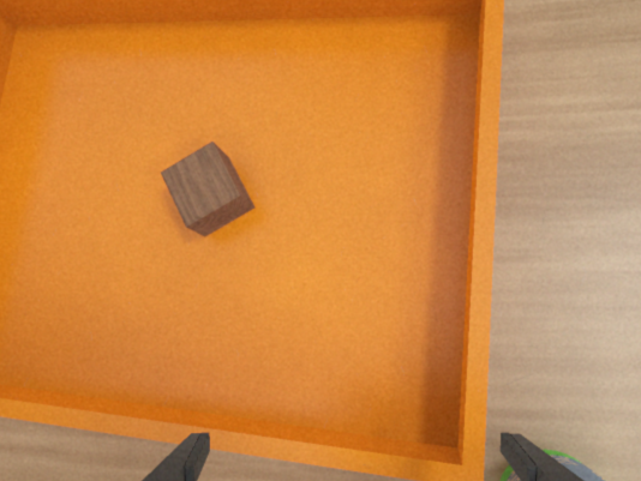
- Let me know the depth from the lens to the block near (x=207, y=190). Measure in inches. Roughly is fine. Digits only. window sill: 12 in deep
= 11
